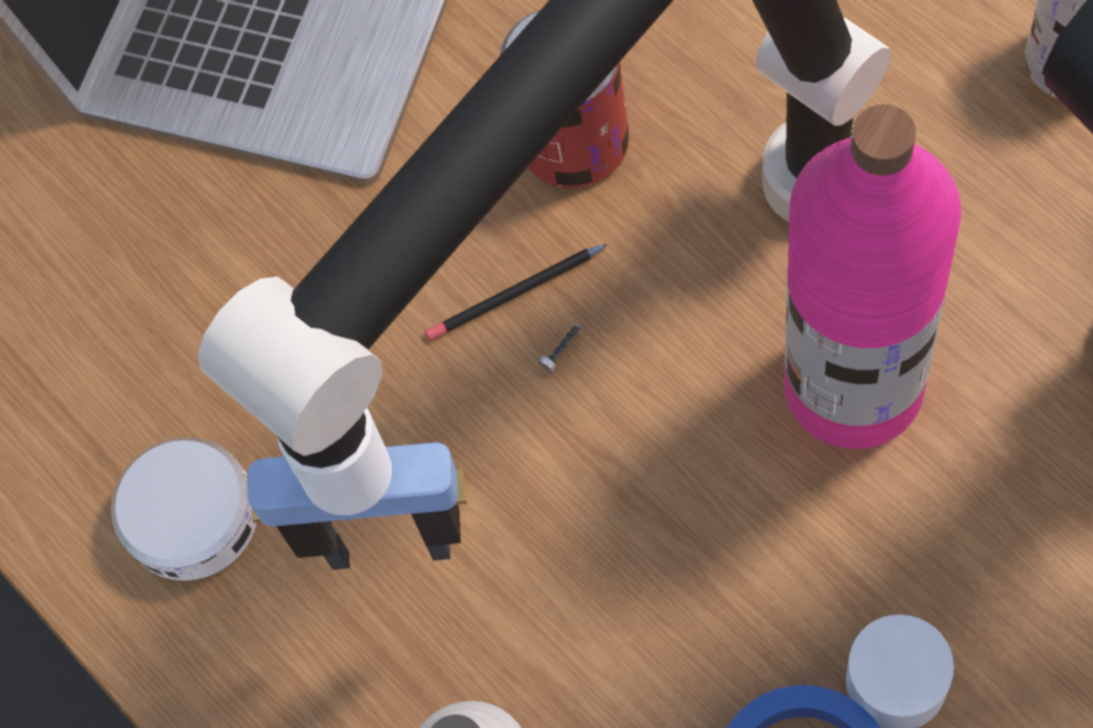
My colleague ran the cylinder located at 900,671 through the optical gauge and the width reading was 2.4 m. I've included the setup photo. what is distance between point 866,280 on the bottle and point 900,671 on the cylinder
Around 9.8 in
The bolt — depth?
Around 47 in
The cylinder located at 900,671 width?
2.4 m can't be right. It looks like about 2.4 in.
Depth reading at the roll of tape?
Around 42.6 in
